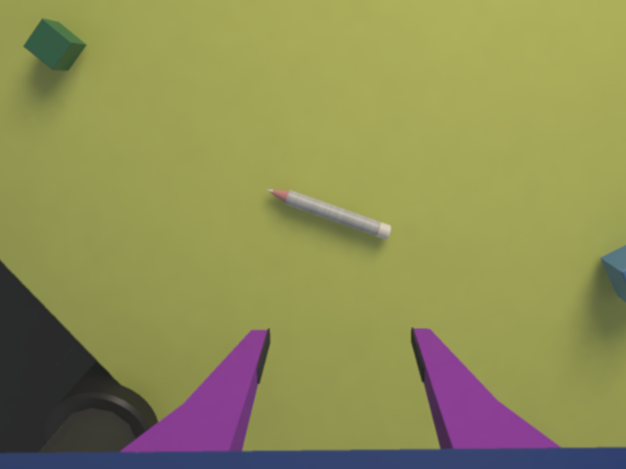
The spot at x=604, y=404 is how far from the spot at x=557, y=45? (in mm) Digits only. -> 295
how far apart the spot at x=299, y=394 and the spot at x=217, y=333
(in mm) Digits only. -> 86
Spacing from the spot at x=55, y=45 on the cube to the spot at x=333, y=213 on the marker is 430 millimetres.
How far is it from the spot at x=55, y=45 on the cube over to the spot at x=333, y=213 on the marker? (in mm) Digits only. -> 430
